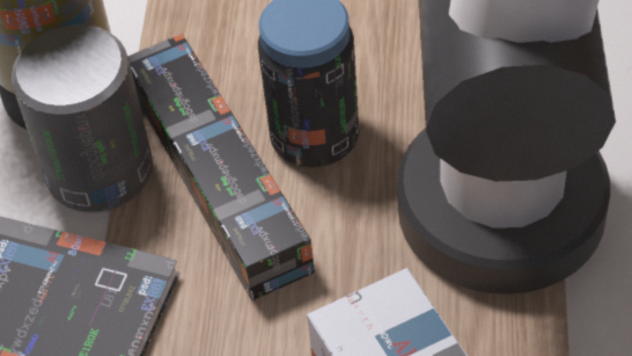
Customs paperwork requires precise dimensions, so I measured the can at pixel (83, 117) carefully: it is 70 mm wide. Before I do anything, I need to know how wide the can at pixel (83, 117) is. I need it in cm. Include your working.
Real size = 7.0 cm (given)
No estimate is needed, so the answer is 7.0 cm.
